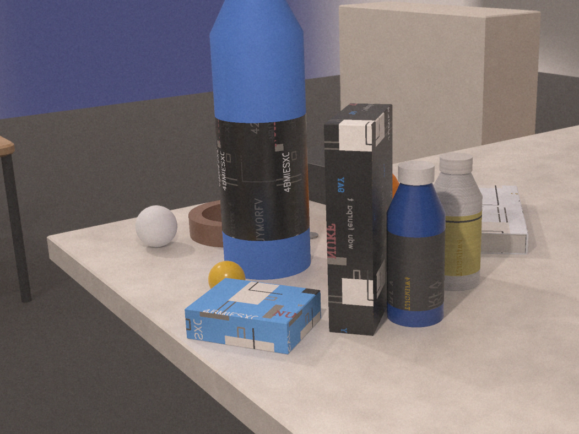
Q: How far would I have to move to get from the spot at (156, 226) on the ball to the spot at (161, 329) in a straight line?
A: Around 7.7 in.
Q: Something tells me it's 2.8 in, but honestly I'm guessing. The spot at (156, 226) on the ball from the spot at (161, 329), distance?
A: 7.7 in
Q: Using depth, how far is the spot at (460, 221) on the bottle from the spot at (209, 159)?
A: roughly 130.9 in
